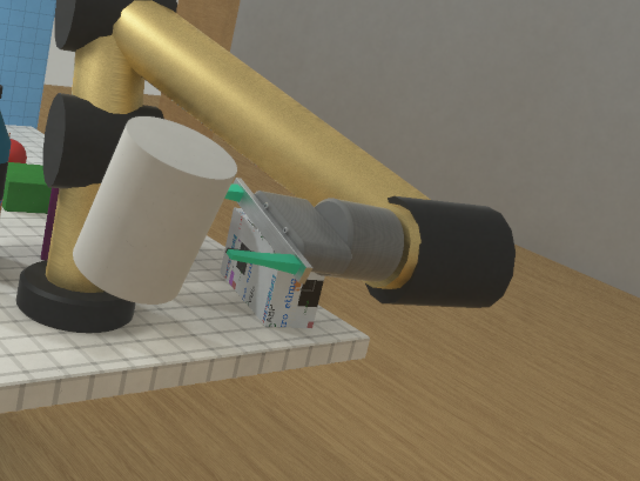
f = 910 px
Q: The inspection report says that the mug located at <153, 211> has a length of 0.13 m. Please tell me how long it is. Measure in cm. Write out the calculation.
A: True size ≈ 13.0 cm (as stated)
There's nothing to calculate: the length is 13.0 cm.
